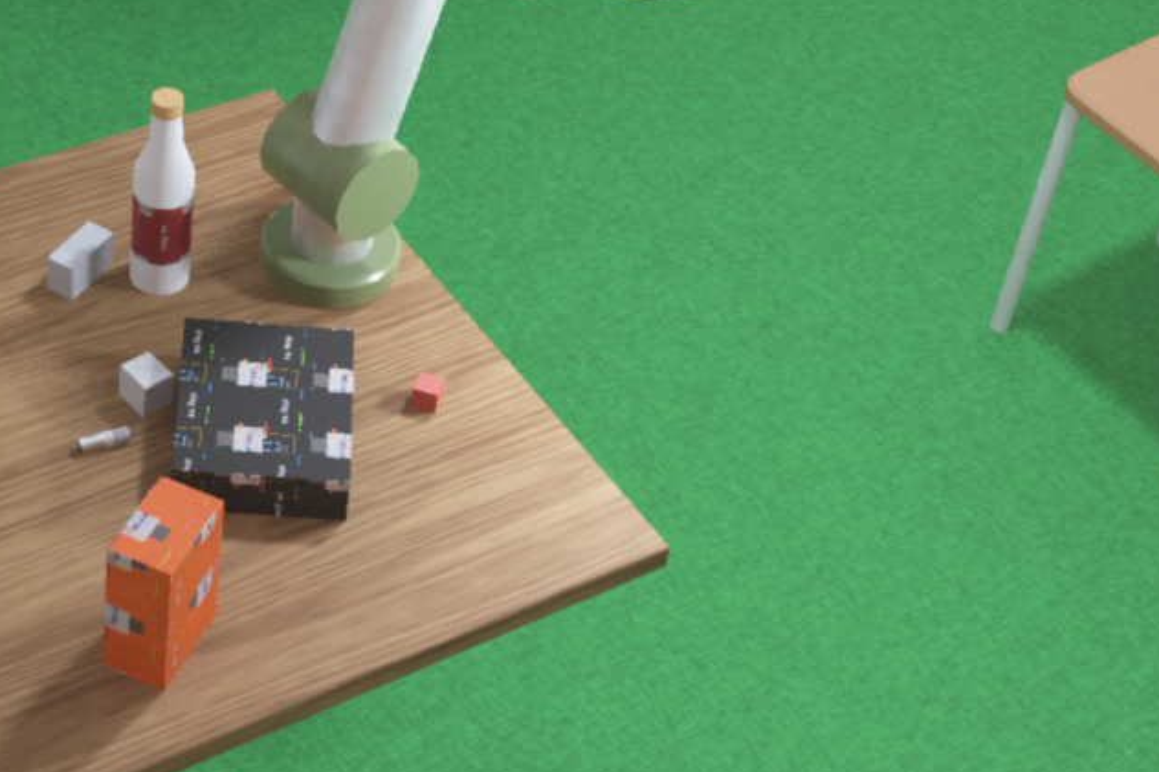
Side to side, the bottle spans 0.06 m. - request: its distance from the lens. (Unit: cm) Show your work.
Physical size ≈ 6.0 cm (your figure)
Endpoints: (132, 190), (193, 192)
Size in the image = √((193 − 132)² + (192 − 190)²) = 61 px
Focal length ≈ 2720 px
Distance from the camera = focal length × physical size / size in the image = 2720 × 6.0 / 61 = 267.5 cm
